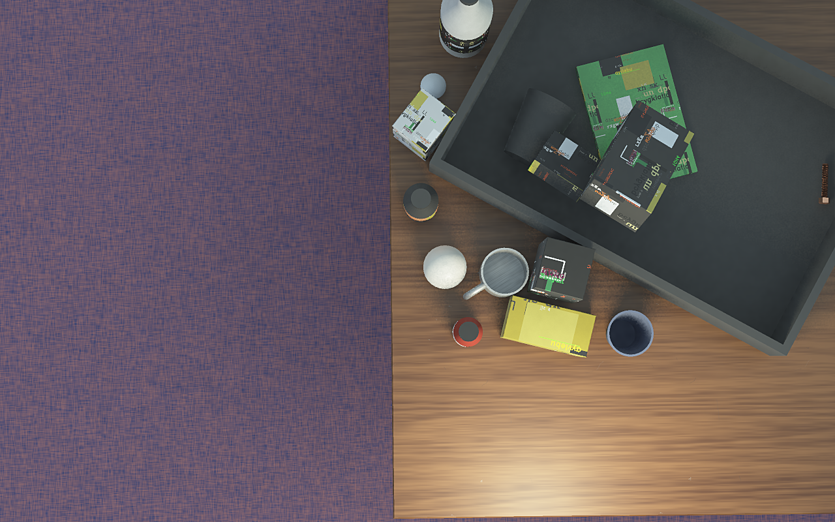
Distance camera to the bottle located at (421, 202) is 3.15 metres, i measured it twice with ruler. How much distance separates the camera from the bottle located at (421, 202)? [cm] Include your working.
Depth ≈ 315.0 cm (as stated)
So the depth is 315.0 cm.
